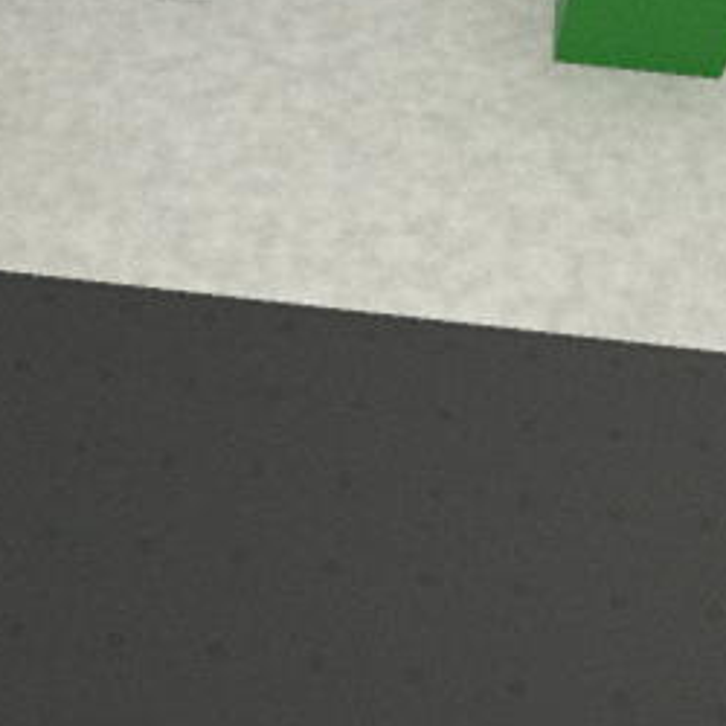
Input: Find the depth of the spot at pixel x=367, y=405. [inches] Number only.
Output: 10.4
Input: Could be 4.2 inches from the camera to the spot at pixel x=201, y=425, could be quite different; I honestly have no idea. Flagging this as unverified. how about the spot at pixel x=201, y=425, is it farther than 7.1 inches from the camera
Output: Yep.
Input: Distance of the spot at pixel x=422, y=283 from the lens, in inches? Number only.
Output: 61.3
